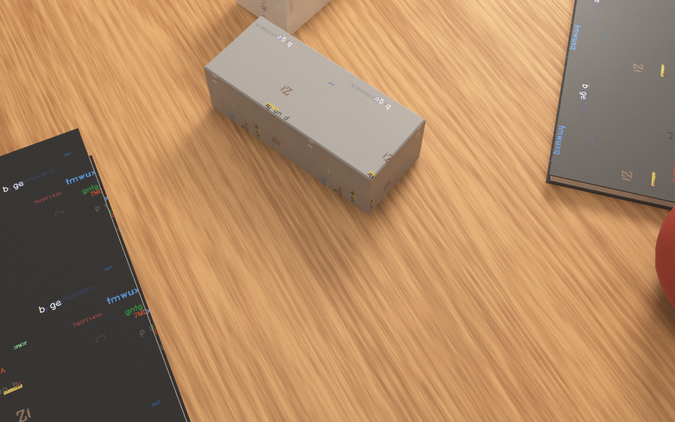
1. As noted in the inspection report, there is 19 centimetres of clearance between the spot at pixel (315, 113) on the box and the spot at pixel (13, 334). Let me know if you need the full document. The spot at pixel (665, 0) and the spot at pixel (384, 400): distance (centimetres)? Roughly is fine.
approx. 32 centimetres
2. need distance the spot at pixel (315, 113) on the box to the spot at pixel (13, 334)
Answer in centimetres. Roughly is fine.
19 centimetres
